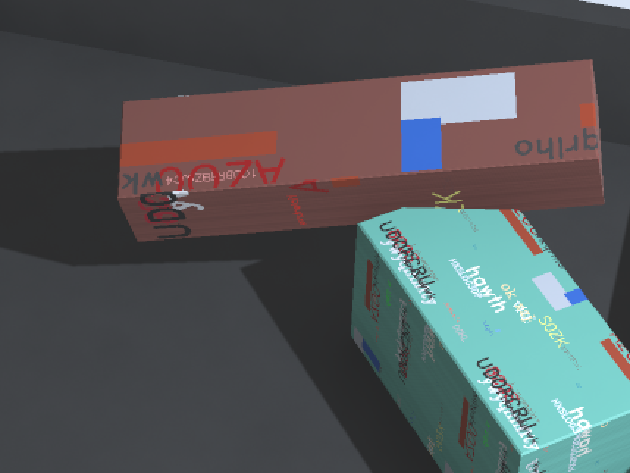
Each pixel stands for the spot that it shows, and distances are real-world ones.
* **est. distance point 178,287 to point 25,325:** 0.07 metres
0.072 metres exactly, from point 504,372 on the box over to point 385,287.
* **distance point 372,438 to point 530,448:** 0.109 metres
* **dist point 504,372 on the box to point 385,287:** 0.072 metres
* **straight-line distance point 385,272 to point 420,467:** 0.084 metres
